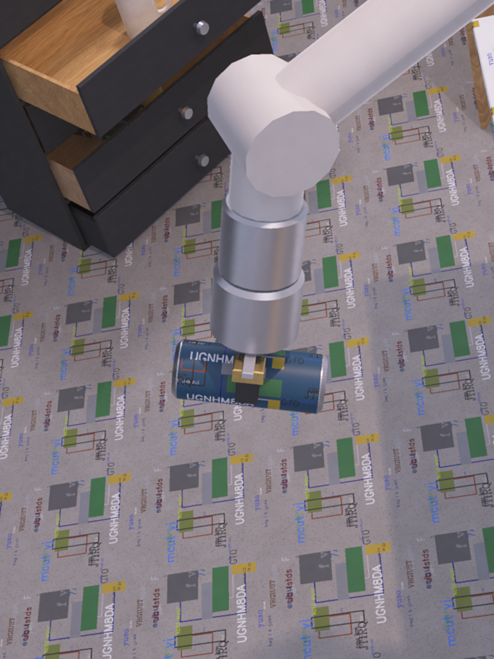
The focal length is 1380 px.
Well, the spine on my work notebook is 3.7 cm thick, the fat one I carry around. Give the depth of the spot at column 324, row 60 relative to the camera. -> 104 cm
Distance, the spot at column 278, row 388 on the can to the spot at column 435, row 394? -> 145 cm
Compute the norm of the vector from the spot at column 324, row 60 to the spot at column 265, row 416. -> 168 cm
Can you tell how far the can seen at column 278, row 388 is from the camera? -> 120 cm
